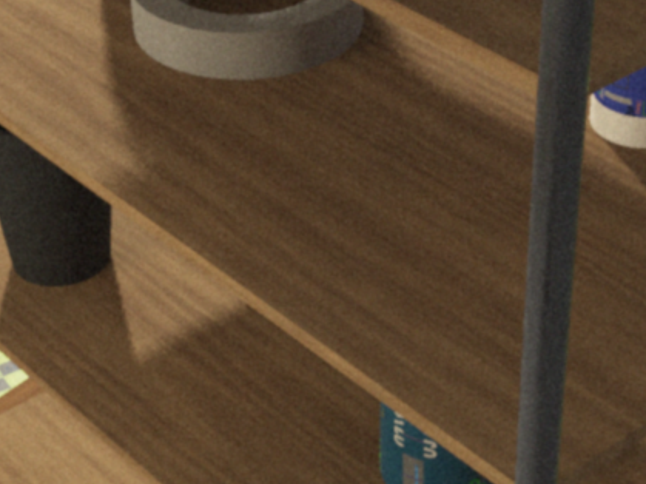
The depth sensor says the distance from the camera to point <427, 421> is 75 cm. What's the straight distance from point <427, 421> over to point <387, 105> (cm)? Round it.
27 cm.
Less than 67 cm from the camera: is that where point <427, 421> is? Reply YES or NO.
NO.
